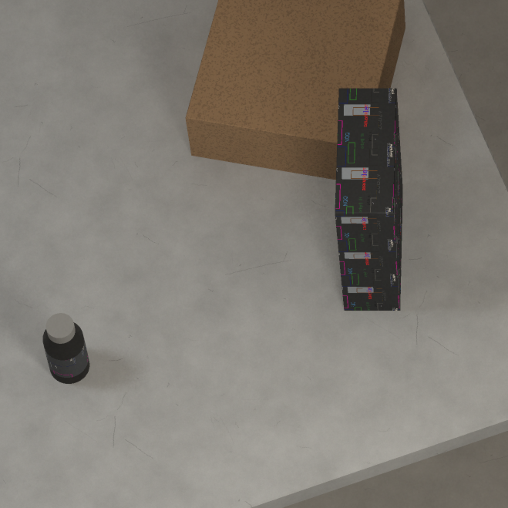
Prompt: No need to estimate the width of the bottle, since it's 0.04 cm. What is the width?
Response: That 0.04 cm doesn't fit this picture. I'd estimate 0.04 metres.

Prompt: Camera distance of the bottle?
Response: ~3.86 metres.

